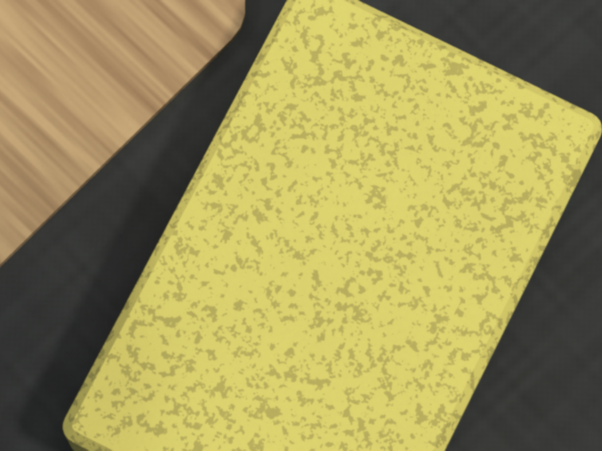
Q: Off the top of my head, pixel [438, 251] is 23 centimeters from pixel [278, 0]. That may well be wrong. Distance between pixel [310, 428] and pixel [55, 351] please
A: Approx. 6.5 centimeters.
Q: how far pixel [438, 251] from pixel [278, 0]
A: Approx. 7.7 centimeters.
